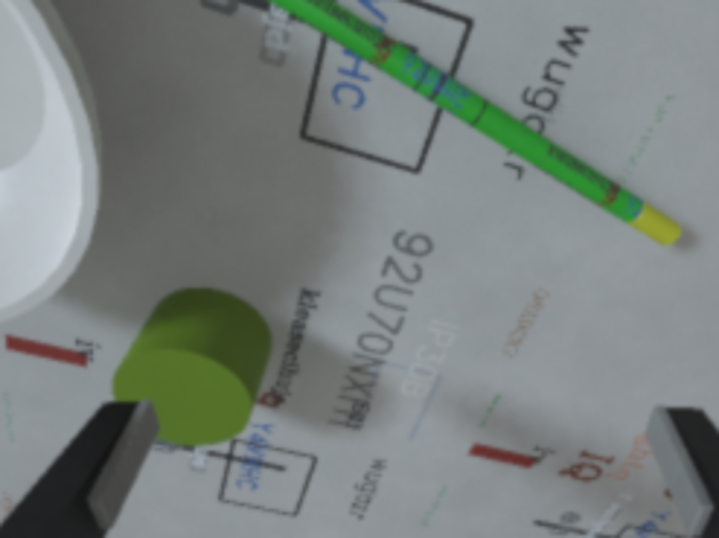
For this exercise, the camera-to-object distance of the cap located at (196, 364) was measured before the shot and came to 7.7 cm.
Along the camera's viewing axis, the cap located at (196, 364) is 7.7 cm out.
